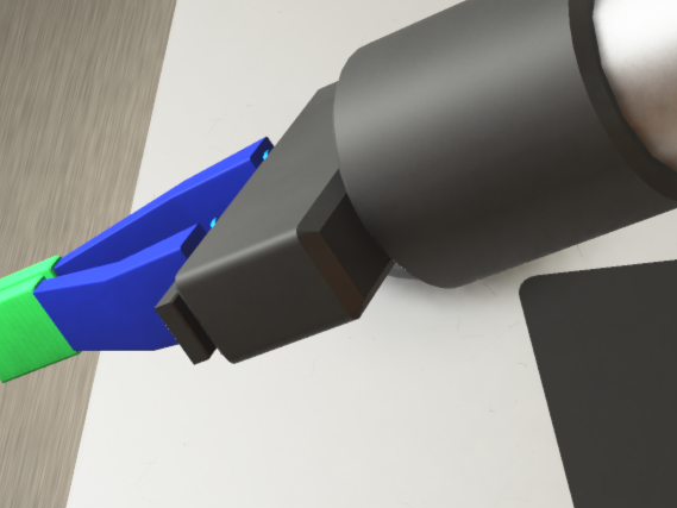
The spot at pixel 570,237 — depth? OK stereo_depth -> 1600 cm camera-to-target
1600 cm can't be right. It looks like about 58.4 cm.
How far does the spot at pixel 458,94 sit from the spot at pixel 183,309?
9 cm
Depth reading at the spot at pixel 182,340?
61 cm
